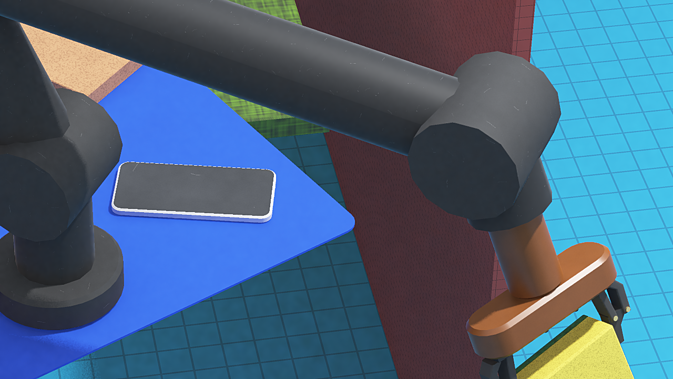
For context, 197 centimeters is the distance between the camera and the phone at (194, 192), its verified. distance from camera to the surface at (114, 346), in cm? 275 centimeters
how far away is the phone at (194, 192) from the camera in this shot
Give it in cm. 197 centimeters
